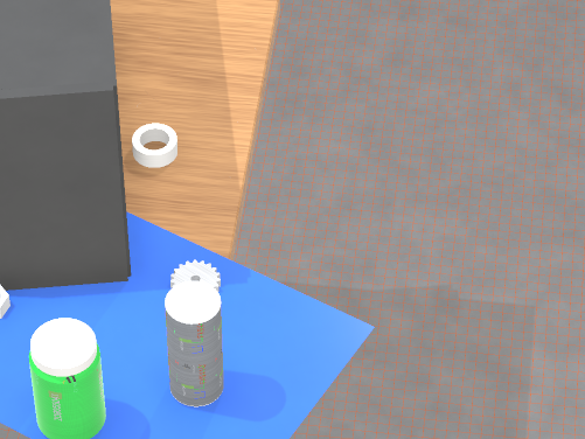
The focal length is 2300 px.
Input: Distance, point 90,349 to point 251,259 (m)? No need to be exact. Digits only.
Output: 1.3
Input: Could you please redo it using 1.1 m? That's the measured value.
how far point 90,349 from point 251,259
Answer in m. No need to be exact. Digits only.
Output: 1.1
